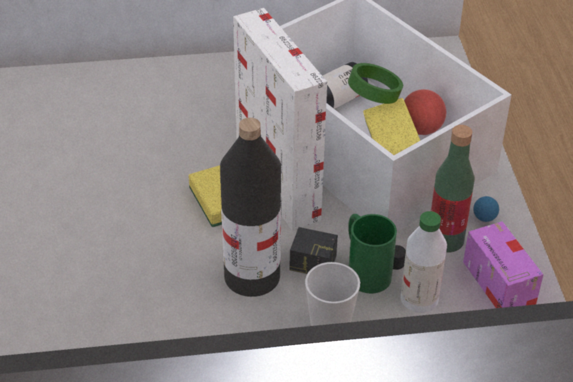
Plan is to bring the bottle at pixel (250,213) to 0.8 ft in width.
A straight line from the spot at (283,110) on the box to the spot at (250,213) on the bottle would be 0.6 ft long.
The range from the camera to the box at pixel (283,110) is 5.7 ft.
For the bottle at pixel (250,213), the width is 0.3 ft.
